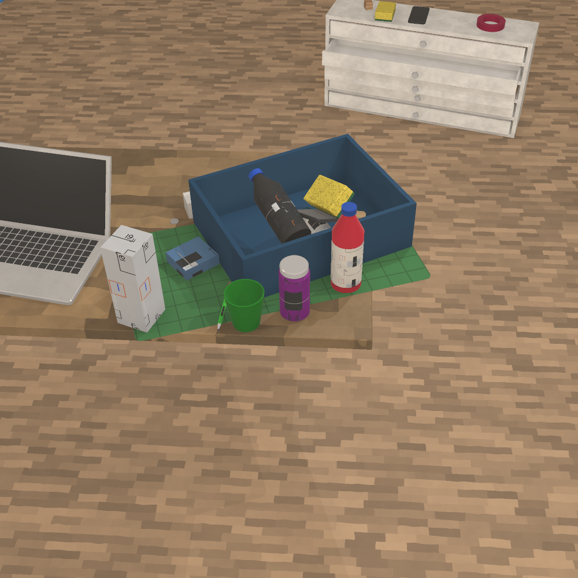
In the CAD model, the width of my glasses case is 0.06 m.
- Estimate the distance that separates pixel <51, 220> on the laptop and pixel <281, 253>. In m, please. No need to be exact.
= 0.6
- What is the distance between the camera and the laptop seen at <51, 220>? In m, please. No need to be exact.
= 1.8
